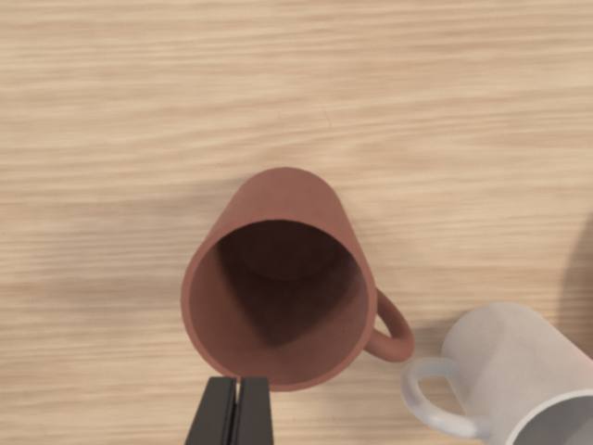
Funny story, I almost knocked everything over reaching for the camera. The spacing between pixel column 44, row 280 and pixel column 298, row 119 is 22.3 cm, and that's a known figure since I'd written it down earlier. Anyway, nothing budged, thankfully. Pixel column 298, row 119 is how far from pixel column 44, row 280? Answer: No need to estimate: it's 22.3 cm.
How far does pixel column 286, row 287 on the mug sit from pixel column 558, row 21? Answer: Straight line: 25 cm.
